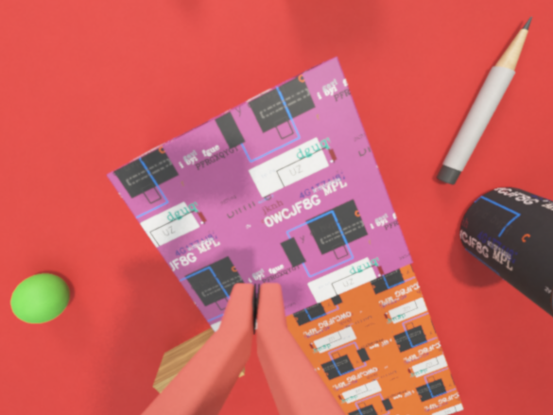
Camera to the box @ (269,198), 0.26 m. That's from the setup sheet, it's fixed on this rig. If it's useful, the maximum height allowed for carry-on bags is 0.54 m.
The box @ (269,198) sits 0.26 m from the camera.
